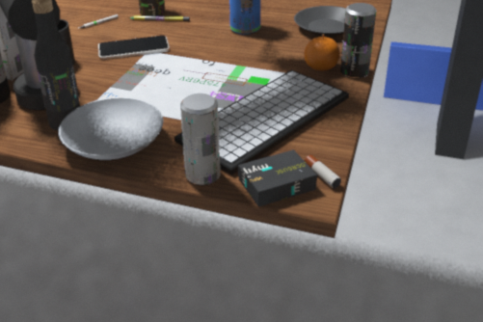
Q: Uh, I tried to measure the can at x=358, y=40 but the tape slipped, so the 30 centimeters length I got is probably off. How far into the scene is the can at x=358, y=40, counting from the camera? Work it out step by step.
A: Actual size ≈ 14.1 cm
Edges: (354, 78), (361, 2)
Apparent size = √((361 − 354)² + (78 − 2)²) = 76 px
Focal length ≈ 600 px
Depth = focal length × actual size ÷ apparent size = 600 × 14.1 ÷ 76 = 111.3 cm
